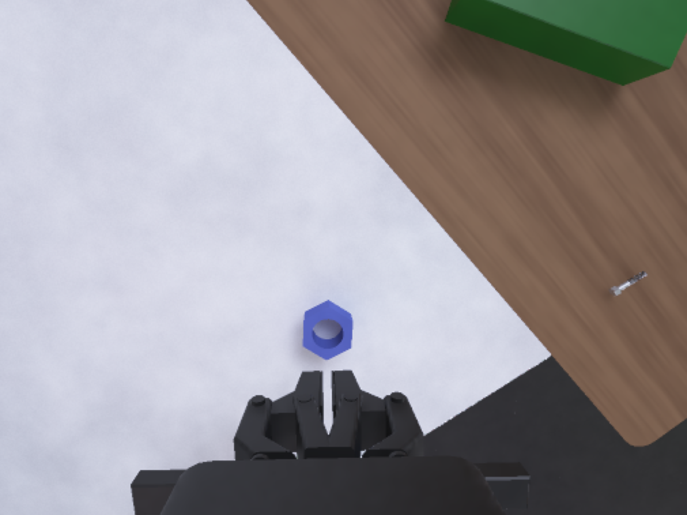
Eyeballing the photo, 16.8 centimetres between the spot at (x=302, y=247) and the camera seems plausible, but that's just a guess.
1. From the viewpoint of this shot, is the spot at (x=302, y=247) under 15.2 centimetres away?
No.
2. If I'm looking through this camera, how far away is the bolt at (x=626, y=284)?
20.8 centimetres.
